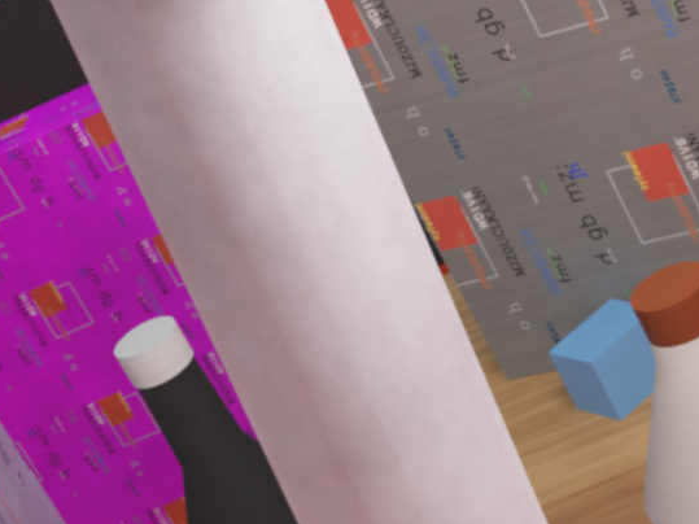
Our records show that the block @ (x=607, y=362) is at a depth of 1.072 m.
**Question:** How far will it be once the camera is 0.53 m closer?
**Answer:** 0.542 m

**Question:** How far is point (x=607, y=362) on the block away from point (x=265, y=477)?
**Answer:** Roughly 0.16 m

